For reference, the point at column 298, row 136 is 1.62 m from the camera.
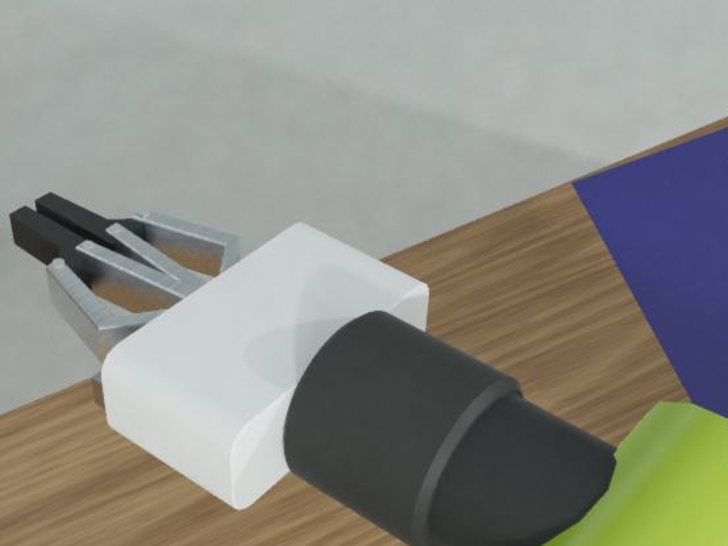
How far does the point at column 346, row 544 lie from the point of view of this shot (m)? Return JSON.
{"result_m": 0.513}
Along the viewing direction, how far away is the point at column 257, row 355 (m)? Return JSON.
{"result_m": 0.345}
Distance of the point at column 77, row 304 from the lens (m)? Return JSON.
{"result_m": 0.374}
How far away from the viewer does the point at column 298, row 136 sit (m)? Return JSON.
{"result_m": 1.62}
